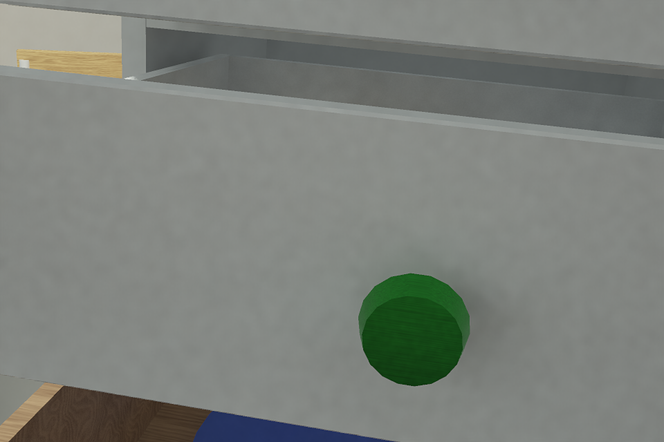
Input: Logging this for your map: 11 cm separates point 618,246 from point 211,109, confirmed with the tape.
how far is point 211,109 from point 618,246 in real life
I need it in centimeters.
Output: 11
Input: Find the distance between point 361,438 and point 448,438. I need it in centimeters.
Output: 18.6
